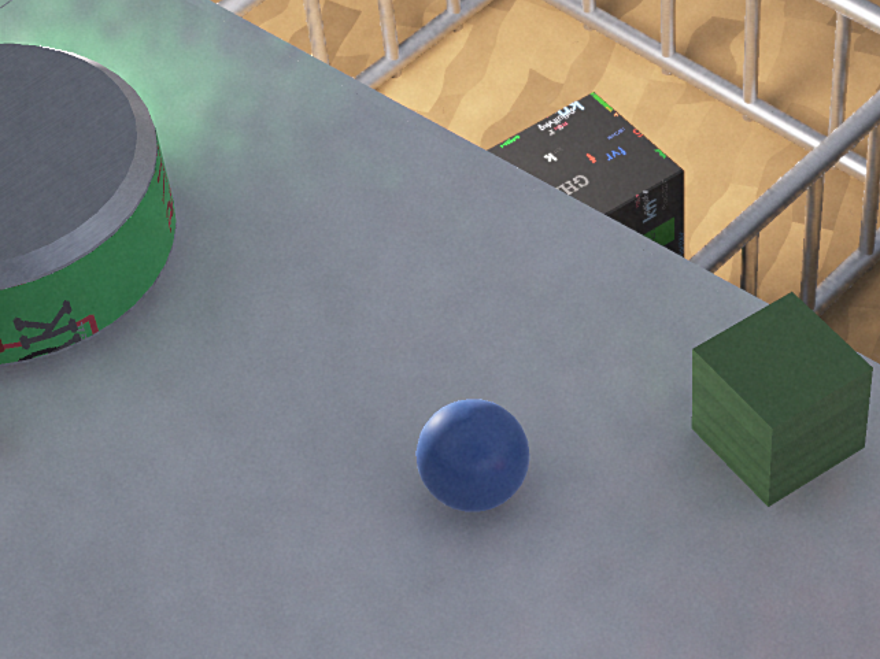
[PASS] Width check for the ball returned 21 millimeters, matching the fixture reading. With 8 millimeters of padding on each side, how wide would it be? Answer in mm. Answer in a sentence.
It works out to 37 millimeters.
